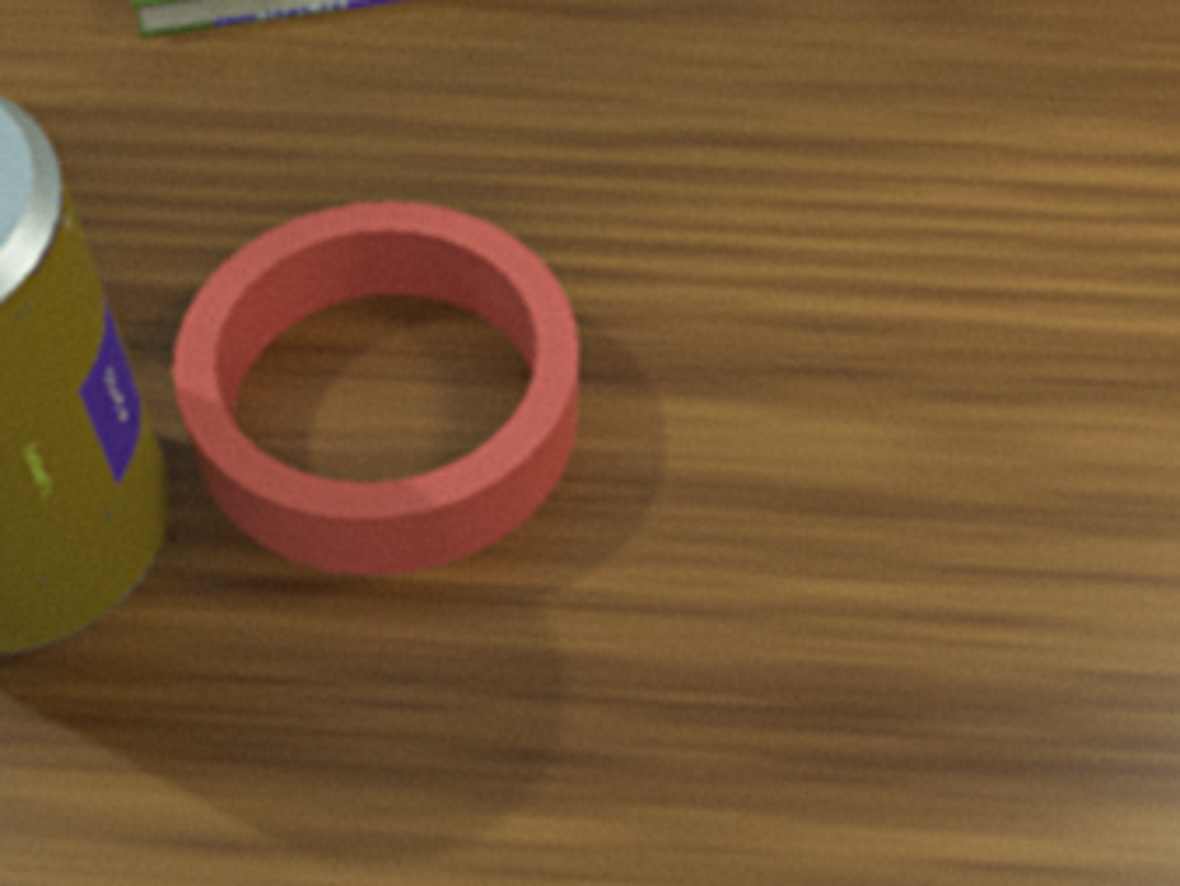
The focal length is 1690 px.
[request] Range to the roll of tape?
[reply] The roll of tape is at a depth of 42.9 cm.
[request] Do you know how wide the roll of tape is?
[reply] The width across the roll of tape works out to 9.3 cm.
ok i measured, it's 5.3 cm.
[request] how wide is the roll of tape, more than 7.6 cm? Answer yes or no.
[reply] no
